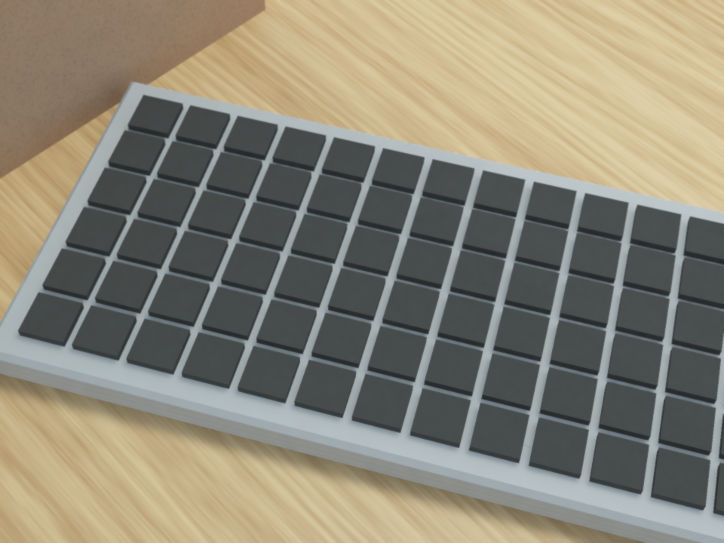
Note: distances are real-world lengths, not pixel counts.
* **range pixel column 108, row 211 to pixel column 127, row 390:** 2.9 inches
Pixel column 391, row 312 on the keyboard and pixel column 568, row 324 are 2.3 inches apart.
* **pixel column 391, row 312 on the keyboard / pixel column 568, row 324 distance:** 2.3 inches
